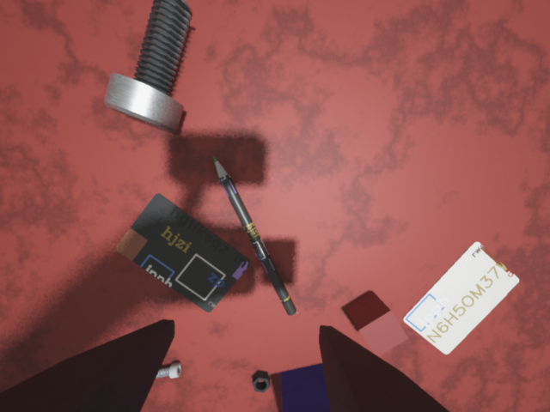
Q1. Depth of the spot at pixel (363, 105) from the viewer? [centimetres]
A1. approx. 15.1 cm

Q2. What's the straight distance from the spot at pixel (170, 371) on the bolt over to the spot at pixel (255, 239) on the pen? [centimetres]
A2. approx. 12.4 cm

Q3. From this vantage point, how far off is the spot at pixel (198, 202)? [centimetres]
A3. approx. 15.6 cm

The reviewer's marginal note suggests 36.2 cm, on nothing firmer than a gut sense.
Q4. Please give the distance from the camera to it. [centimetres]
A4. approx. 15.6 cm

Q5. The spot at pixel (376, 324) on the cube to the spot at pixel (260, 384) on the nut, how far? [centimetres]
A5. approx. 10.9 cm

